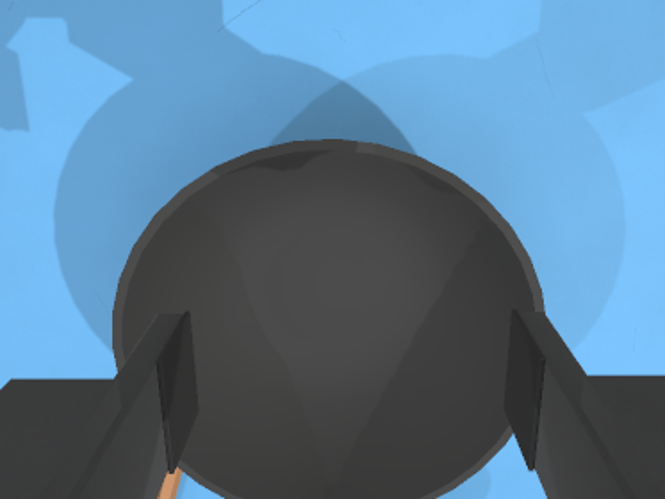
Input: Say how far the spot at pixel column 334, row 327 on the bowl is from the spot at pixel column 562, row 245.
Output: around 92 millimetres
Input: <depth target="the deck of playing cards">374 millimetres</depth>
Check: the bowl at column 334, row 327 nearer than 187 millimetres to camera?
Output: no
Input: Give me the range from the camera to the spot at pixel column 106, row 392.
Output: around 90 millimetres
